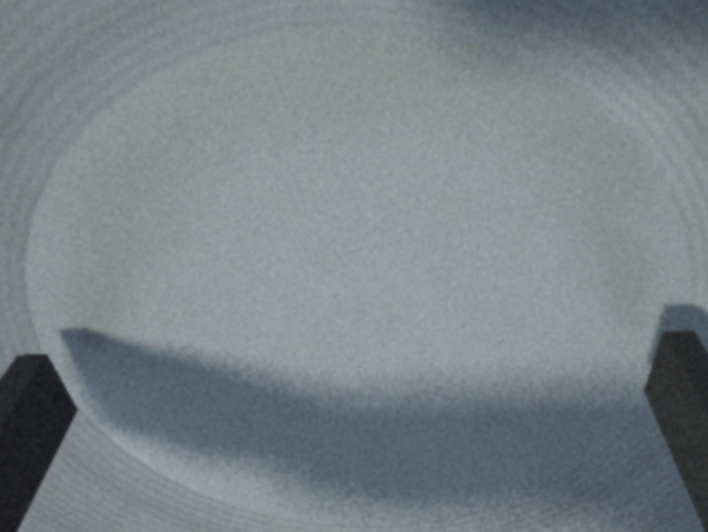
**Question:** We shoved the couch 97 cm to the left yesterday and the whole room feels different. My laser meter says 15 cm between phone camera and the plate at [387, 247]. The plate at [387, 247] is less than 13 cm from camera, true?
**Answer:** no

